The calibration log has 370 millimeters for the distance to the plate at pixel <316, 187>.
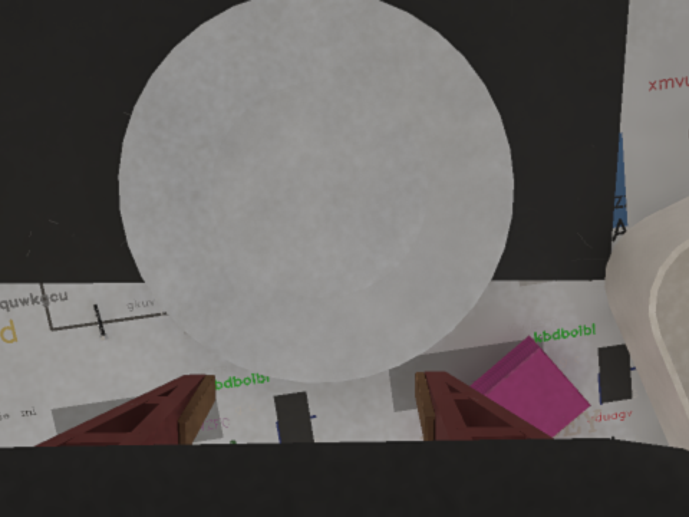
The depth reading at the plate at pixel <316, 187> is 370 millimeters.
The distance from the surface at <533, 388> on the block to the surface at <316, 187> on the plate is 156 millimeters.
